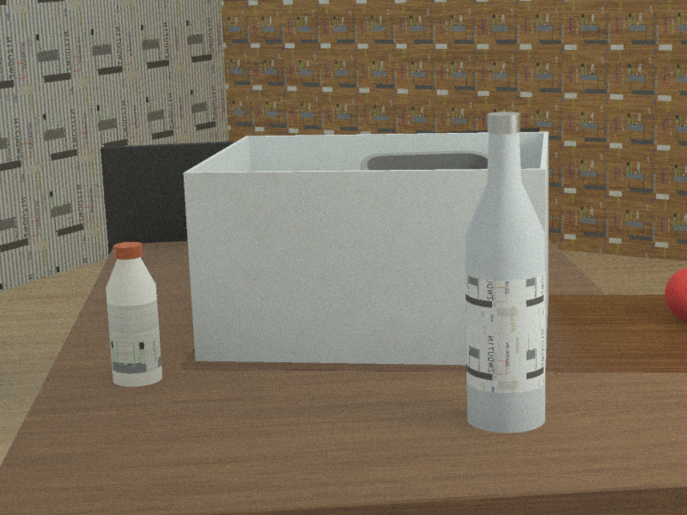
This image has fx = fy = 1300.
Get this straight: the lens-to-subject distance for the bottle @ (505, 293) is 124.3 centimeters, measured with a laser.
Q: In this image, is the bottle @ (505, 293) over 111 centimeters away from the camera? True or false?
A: True
